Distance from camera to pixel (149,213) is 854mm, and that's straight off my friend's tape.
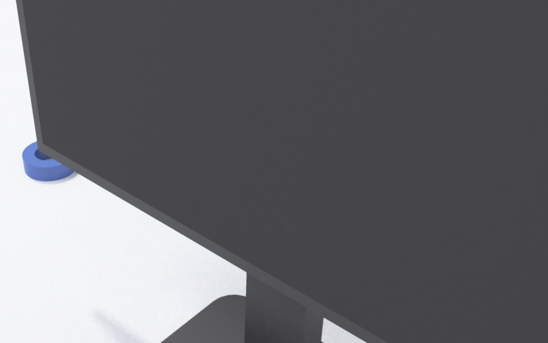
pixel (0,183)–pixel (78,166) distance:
363mm
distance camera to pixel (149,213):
854mm
